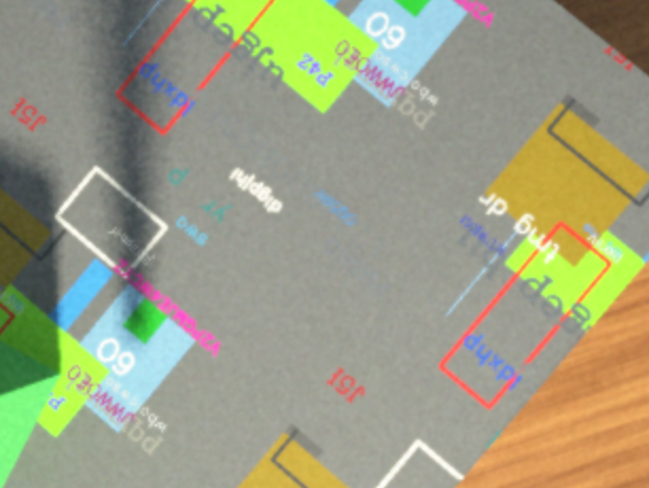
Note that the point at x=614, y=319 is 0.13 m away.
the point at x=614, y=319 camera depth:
0.13 m.
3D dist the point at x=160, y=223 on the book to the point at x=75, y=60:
0.03 m.
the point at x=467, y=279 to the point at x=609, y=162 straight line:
0.03 m.
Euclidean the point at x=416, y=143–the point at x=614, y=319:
0.05 m.
